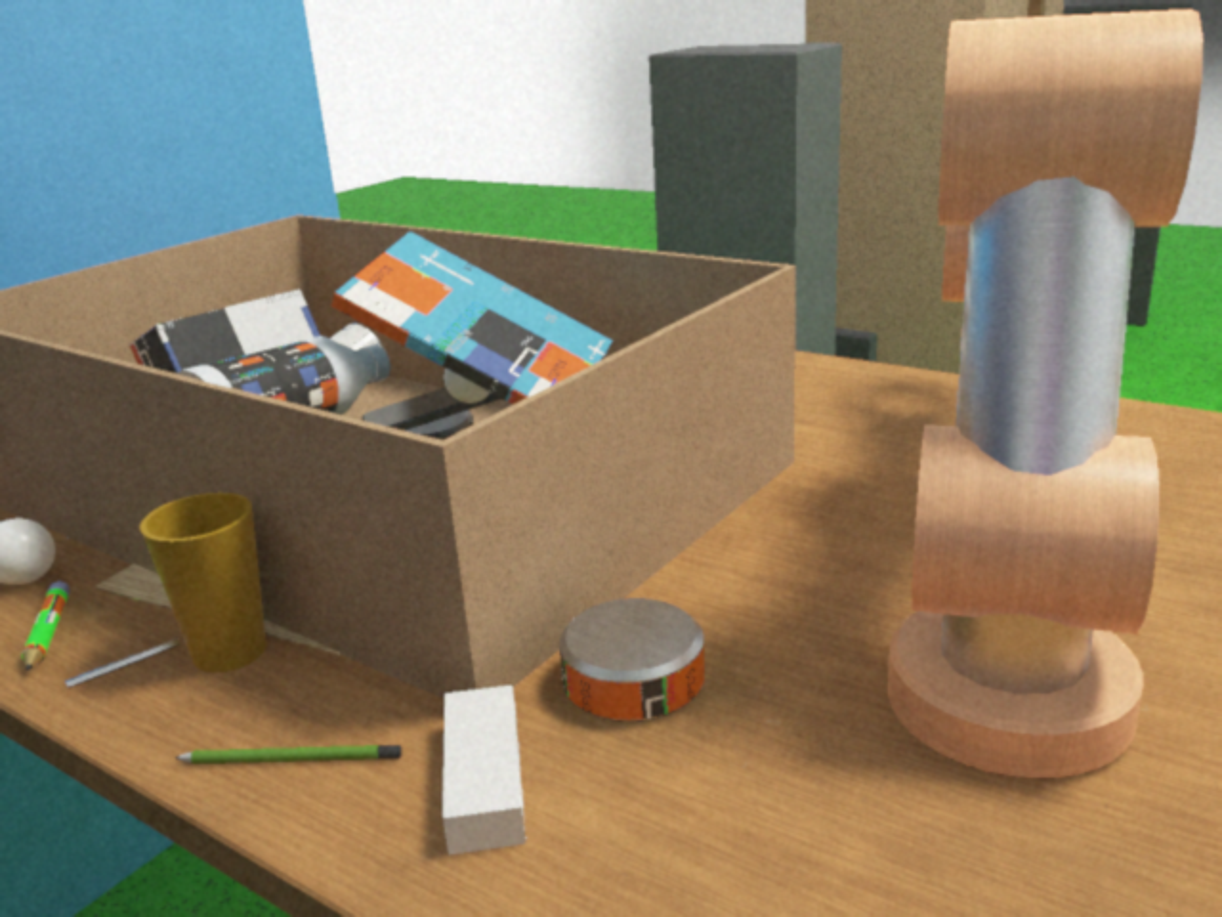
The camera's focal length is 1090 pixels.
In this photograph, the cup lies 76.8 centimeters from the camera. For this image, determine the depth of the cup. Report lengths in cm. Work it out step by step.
Distance ~ 76.8 cm, as given
There's nothing to calculate: the depth is 76.8 cm.
